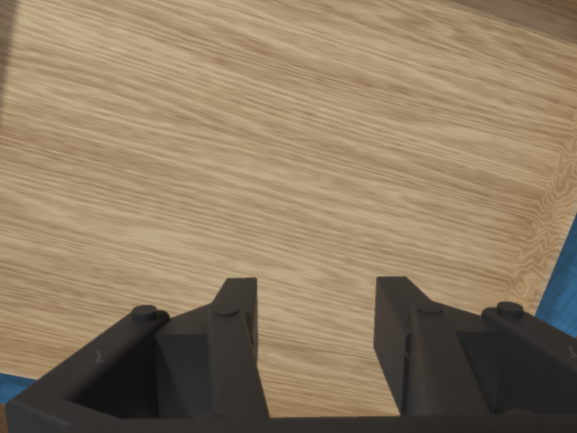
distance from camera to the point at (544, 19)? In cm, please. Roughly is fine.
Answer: About 27 cm.
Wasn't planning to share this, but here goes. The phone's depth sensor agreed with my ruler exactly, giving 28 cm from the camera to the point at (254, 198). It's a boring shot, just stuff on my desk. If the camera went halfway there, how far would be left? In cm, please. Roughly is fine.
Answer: 14 cm.
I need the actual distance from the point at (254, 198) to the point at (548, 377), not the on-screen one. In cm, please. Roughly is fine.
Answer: About 21 cm.
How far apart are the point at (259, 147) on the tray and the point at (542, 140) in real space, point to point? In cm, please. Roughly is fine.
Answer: About 16 cm.
